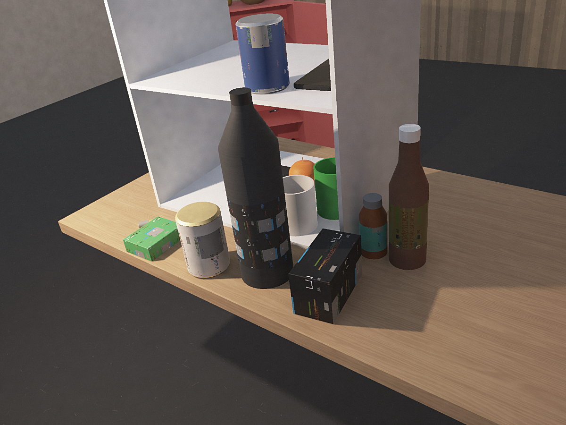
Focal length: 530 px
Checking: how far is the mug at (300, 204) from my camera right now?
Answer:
92.1 cm
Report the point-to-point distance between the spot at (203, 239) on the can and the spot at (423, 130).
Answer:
220.3 cm
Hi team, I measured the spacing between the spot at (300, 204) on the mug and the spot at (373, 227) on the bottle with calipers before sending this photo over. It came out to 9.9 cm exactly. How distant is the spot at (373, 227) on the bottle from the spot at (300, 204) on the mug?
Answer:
9.9 cm
